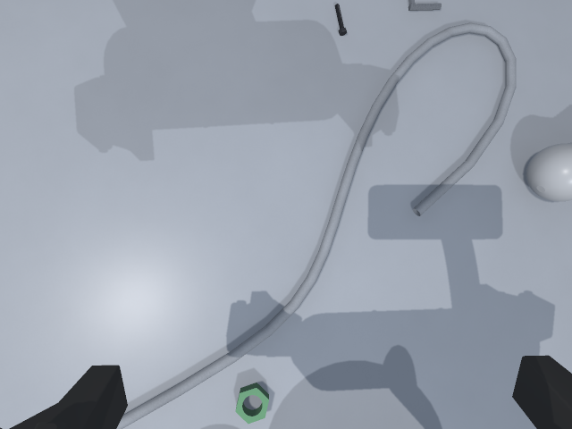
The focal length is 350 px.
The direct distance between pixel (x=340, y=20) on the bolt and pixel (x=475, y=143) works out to 117 millimeters.
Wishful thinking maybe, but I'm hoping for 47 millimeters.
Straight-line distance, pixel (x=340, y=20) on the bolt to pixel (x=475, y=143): 117 millimeters.
